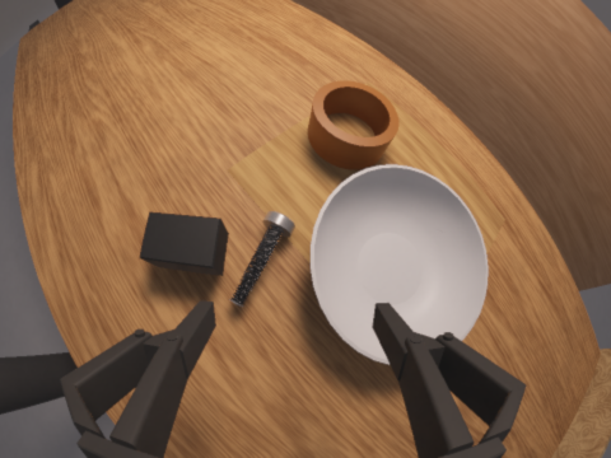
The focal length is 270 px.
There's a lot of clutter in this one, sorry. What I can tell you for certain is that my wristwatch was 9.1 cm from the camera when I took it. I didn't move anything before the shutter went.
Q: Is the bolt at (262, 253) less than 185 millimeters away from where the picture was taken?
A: no
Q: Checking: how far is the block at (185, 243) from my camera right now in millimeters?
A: 204 millimeters or so.
